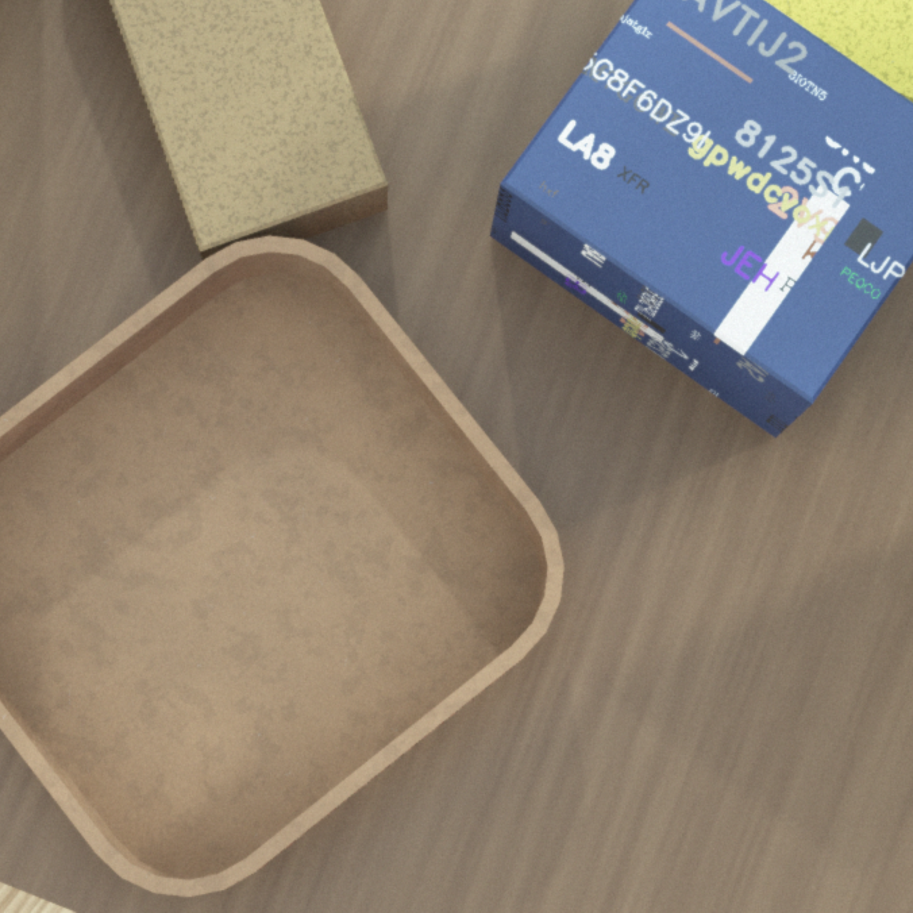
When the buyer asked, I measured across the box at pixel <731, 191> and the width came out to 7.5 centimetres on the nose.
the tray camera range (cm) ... 62.8
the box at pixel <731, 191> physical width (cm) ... 7.5
